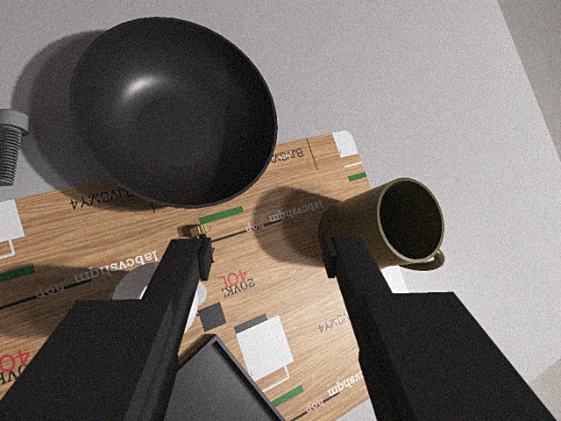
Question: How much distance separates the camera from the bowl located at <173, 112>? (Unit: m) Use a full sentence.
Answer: The distance from the camera to the bowl located at <173, 112> is 0.387 metres.

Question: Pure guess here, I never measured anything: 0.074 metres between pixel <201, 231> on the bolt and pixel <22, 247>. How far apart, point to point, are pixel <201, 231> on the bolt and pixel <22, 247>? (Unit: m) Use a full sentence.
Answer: The vector from pixel <201, 231> on the bolt to pixel <22, 247> has a length of 0.143 metres.

